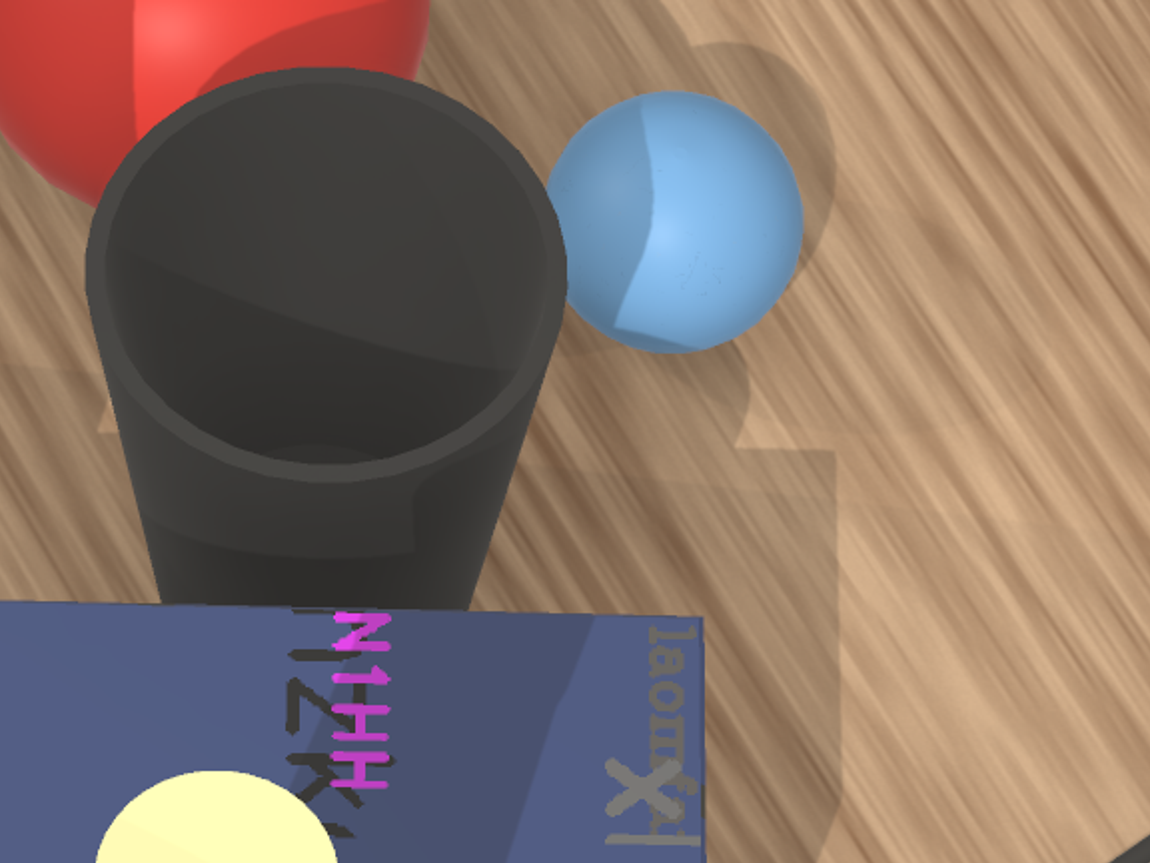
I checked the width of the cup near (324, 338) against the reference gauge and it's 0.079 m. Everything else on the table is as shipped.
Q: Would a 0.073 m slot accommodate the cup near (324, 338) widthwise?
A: no
